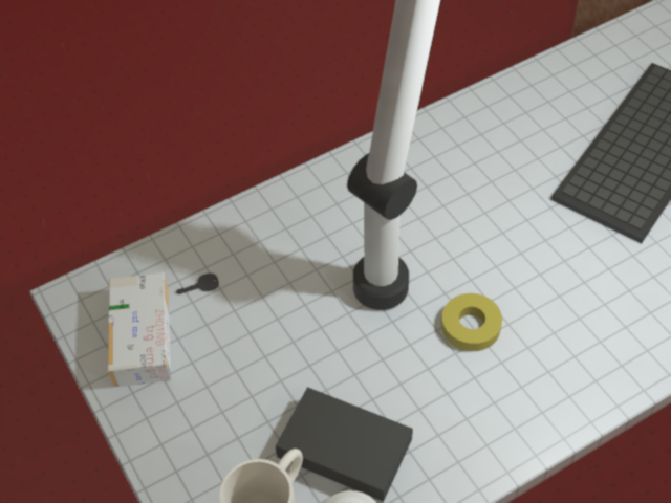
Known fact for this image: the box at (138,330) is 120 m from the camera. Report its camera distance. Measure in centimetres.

120 m can't be right. It looks like about 124.7 centimetres.

